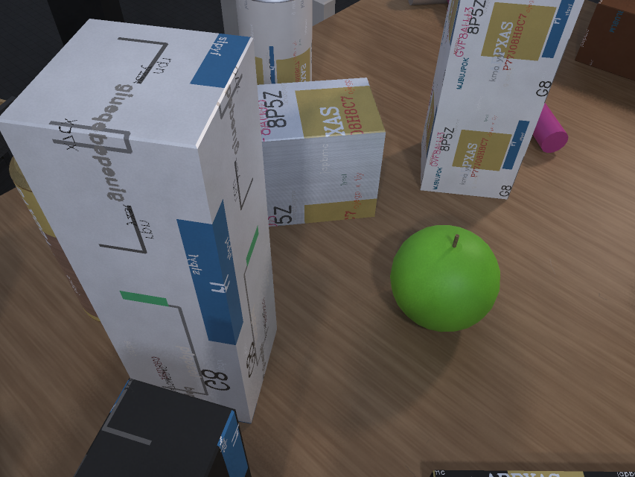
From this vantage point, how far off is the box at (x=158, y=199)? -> about 19.8 cm
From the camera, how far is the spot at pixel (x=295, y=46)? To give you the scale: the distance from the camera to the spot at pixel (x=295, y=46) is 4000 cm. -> That 4000 cm doesn't fit this picture. I'd estimate 48.5 cm.
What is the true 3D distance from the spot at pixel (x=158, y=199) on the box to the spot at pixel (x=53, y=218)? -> about 5.1 cm
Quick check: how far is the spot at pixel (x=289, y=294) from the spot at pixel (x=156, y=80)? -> about 23.1 cm
